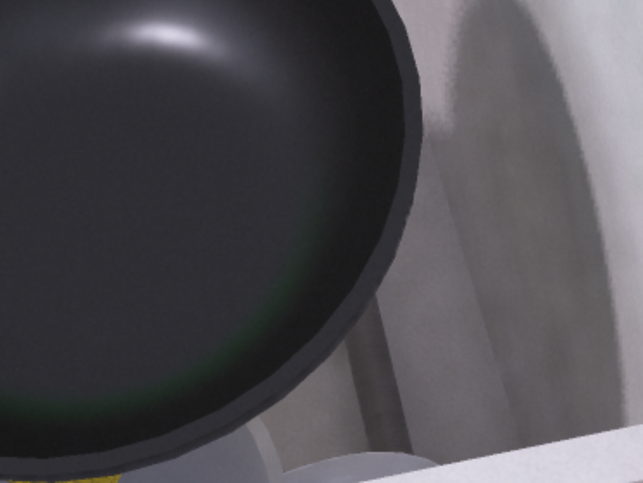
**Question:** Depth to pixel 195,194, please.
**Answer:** 62.3 centimetres

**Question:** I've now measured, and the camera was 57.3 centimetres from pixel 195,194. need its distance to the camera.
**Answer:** 57.3 centimetres

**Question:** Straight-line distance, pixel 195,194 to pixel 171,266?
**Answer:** 1.3 centimetres

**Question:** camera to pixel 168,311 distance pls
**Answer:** 56.4 centimetres

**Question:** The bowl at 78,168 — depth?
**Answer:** 57.9 centimetres

